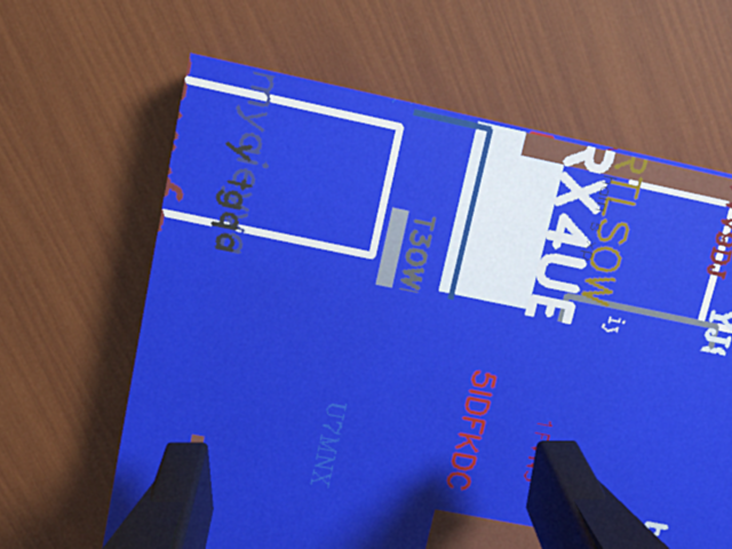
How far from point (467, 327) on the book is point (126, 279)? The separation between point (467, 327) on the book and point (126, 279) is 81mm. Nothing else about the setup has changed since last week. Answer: 81mm
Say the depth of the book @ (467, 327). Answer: 145mm
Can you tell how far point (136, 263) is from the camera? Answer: 151mm
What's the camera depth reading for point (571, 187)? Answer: 143mm
